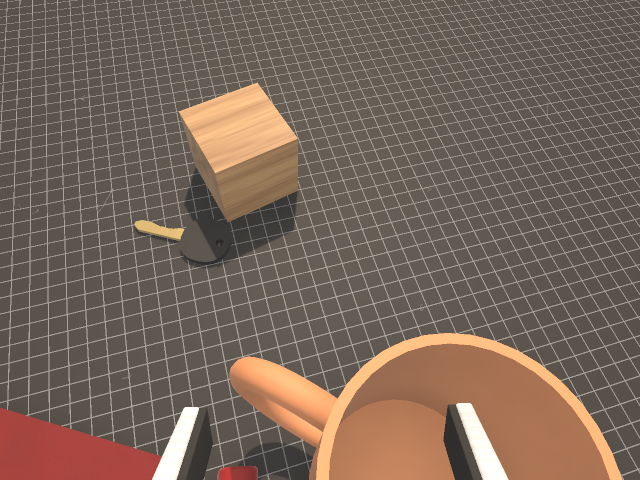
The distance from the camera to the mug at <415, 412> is 7.8 inches.
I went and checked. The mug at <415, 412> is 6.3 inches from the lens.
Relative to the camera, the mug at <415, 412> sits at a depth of 6.3 inches.
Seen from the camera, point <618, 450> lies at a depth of 6.3 inches.
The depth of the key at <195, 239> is 7.5 inches.
